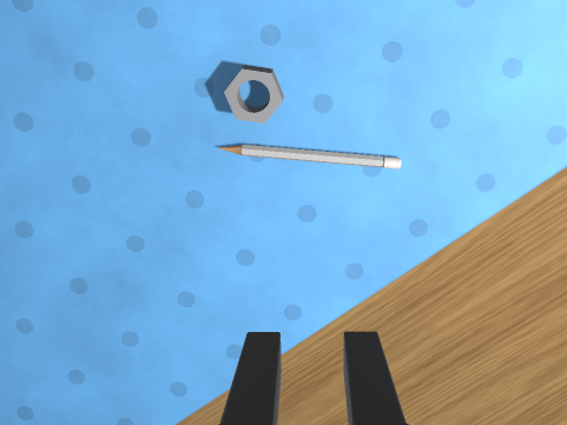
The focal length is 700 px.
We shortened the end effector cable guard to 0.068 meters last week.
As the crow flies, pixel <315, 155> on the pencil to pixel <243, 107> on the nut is 0.057 meters.
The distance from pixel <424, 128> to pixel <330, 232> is 0.096 meters.
